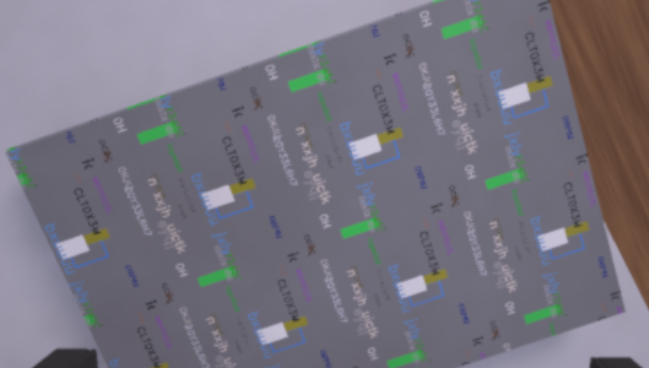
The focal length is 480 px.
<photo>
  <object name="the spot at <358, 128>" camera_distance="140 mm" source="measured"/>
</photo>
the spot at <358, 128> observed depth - 140 mm
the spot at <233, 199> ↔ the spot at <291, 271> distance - 28 mm
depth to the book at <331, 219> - 144 mm
